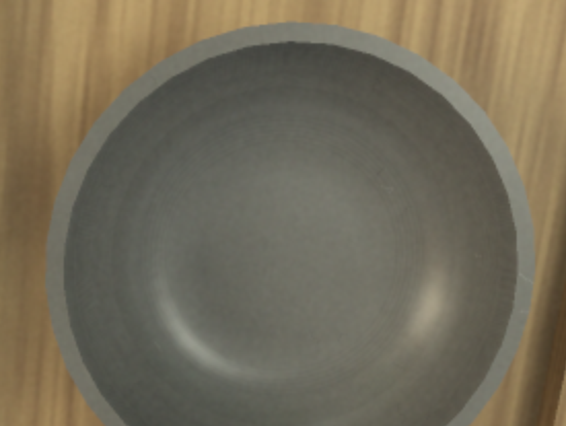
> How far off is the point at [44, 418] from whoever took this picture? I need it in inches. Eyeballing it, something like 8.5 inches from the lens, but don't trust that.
7.2 inches
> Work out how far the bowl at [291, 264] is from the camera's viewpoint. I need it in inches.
7.1 inches
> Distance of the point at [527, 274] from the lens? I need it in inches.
6.5 inches
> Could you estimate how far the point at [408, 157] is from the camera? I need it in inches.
6.9 inches
